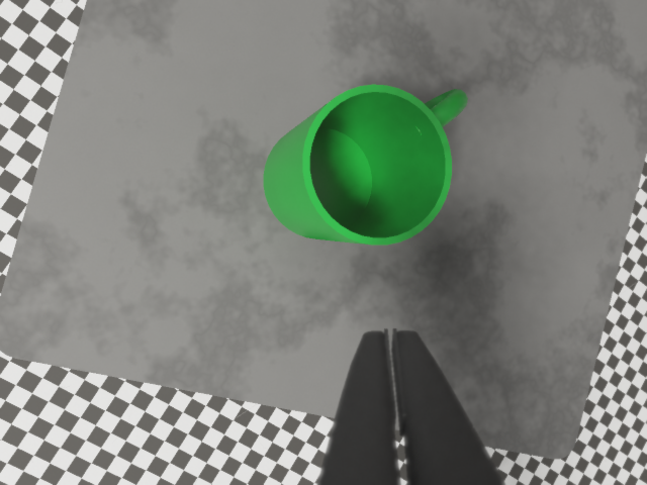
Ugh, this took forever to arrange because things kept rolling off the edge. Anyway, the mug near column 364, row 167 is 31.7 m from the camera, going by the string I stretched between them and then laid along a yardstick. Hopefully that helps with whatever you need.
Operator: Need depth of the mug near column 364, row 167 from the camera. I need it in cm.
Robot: About 31.7 centimetres, going by the photo. Is 31.7 m a typo?
